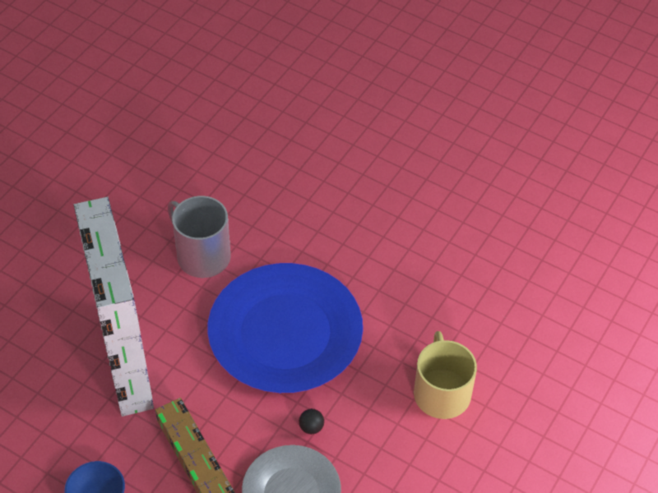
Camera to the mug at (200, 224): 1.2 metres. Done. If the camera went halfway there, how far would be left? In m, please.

0.6 metres.

